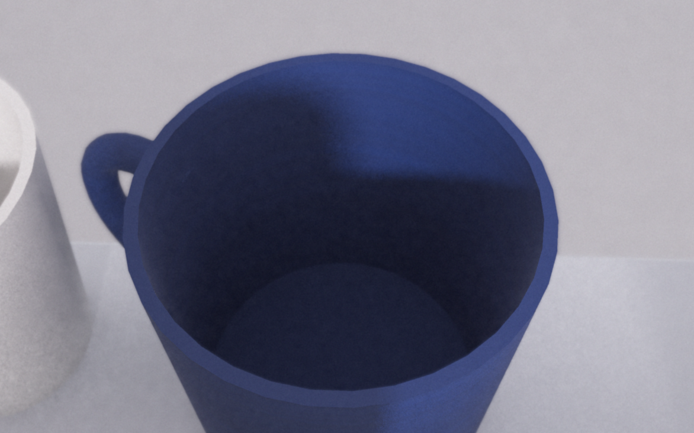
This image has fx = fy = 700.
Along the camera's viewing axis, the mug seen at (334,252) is 24.1 cm out.
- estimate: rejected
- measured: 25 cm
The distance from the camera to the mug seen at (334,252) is 25 cm.
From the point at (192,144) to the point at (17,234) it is 4.7 cm.
